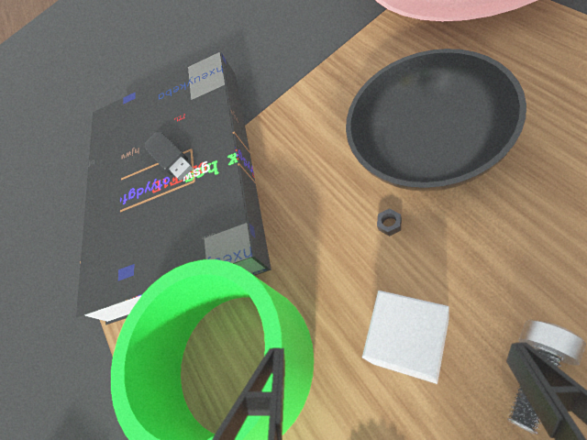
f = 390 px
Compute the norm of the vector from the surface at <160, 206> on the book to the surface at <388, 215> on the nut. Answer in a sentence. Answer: The distance from the surface at <160, 206> on the book to the surface at <388, 215> on the nut is 14.9 centimetres.
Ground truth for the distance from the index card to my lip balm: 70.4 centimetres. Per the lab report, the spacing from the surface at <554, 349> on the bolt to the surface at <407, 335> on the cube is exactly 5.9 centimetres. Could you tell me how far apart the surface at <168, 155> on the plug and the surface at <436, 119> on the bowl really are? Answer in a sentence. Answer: Going straight from the surface at <168, 155> on the plug to the surface at <436, 119> on the bowl covers 18 centimetres.
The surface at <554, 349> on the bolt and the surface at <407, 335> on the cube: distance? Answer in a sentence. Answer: The surface at <554, 349> on the bolt and the surface at <407, 335> on the cube are 5.9 centimetres apart.
